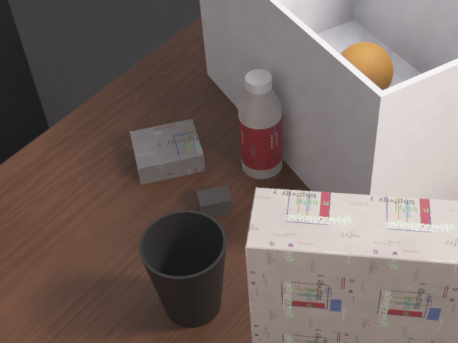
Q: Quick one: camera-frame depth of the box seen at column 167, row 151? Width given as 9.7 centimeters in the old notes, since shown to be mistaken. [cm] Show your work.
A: True span ≈ 8.2 cm
Opposite edges: (135, 158), (200, 144)
Span in pixels = √((200 - 135)² + (158 - 144)²) = 66 px
Focal length ≈ 720 px
Depth = focal length · true span / span in pixels = 720 · 8.2 / 66 = 89.5 cm
